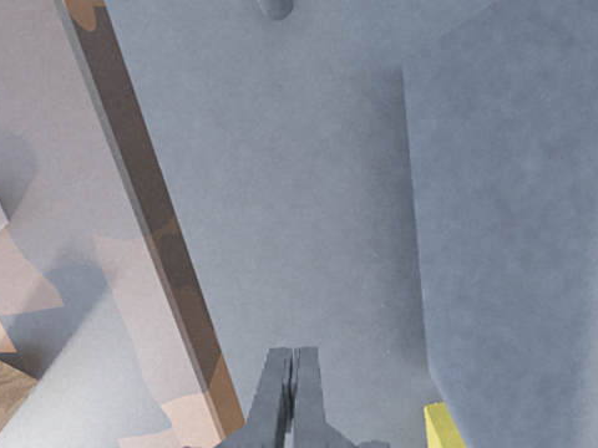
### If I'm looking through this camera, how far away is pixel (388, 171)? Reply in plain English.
The camera is separated from pixel (388, 171) by 92.5 cm.

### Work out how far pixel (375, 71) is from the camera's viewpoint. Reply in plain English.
The distance from the camera to pixel (375, 71) is 84.4 cm.

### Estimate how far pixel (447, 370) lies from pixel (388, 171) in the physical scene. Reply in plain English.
Between pixel (388, 171) and pixel (447, 370), the distance is 63.1 cm.

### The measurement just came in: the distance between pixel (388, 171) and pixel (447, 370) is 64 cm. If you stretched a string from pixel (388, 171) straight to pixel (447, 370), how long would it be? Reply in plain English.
The distance from pixel (388, 171) to pixel (447, 370) is 64 cm.

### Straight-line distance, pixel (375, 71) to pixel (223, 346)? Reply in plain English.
From pixel (375, 71) to pixel (223, 346) it is 103.6 cm.

